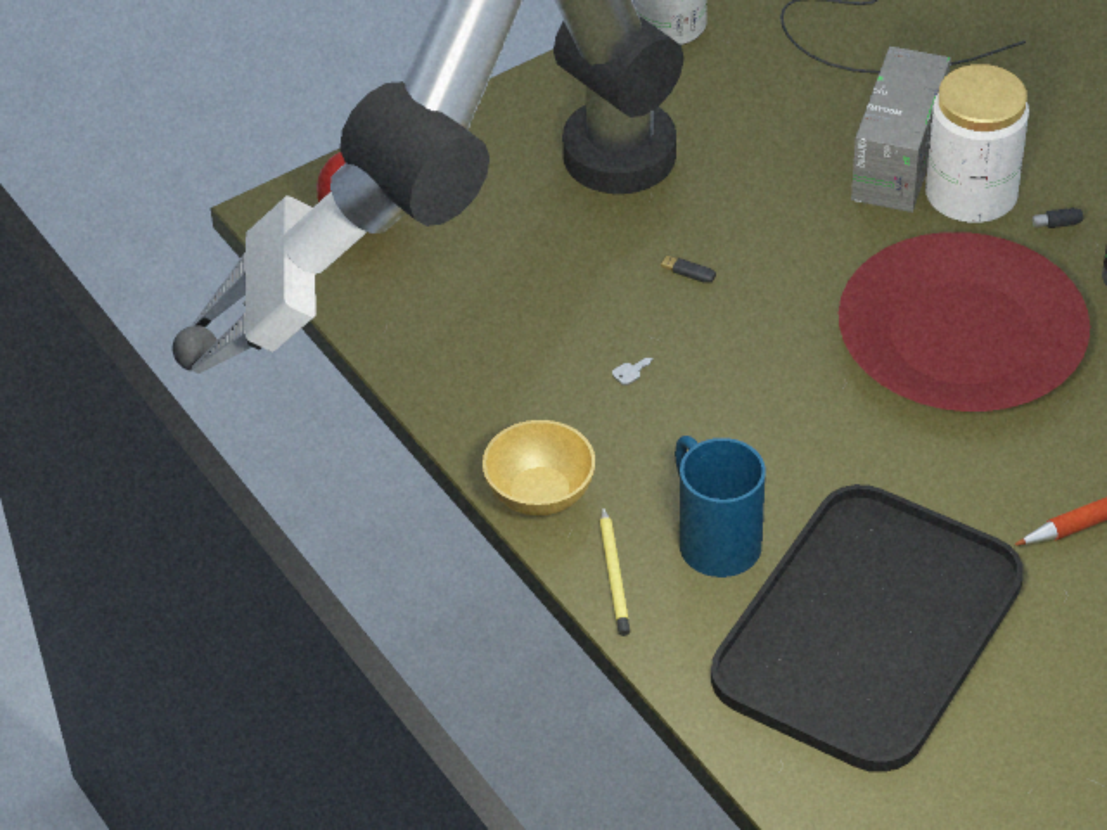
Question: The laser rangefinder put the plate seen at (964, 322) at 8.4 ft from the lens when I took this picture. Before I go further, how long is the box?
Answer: 0.5 ft

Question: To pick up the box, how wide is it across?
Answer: 0.2 ft

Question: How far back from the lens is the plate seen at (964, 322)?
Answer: 8.4 ft

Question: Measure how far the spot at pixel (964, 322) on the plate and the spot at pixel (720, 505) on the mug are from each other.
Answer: 1.2 ft

